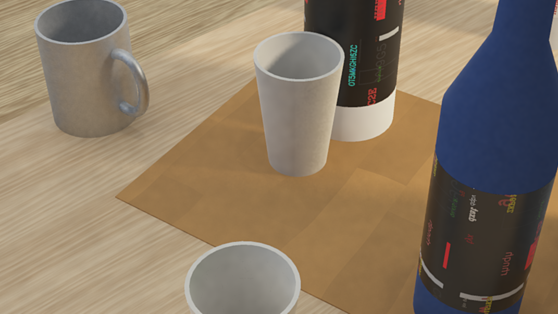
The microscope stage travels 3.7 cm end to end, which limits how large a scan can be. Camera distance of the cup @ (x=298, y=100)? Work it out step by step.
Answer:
Actual span: about 6.5 cm
Edges: (259, 96), (334, 110)
Span in pixels = sqrt((334 - 259)^2 + (110 - 96)^2) = 76 px
Focal length: about 830 px
Depth = focal length * actual span / span in pixels = 830 * 6.5 / 76 = 71.0 cm
